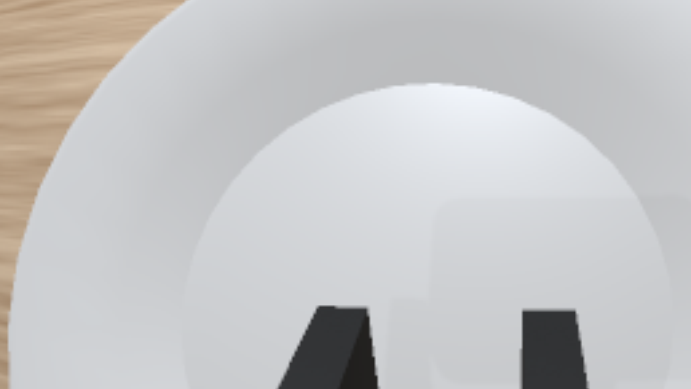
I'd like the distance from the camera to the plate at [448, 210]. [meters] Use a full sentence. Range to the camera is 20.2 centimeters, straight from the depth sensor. Relative to the camera, the plate at [448, 210] sits at a depth of 0.202 m.
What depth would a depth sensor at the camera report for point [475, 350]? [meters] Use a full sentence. Point [475, 350] has a depth from the camera of 0.184 m.
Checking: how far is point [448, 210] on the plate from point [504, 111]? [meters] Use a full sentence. A string stretched from point [448, 210] on the plate to point [504, 111] would measure 0.04 m.
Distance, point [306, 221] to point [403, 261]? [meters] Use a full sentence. Going straight from point [306, 221] to point [403, 261] covers 0.036 m.
